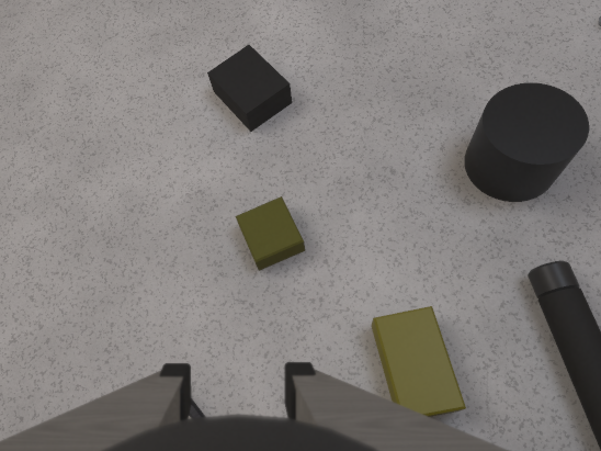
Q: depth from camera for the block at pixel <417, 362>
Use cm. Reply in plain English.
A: The block at pixel <417, 362> has a depth from the camera of 18.1 cm.
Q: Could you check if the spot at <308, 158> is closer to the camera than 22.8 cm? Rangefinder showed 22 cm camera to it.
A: Yes.
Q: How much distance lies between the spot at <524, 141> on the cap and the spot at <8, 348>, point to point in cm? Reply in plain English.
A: Straight-line distance, the spot at <524, 141> on the cap to the spot at <8, 348>: 20.7 cm.
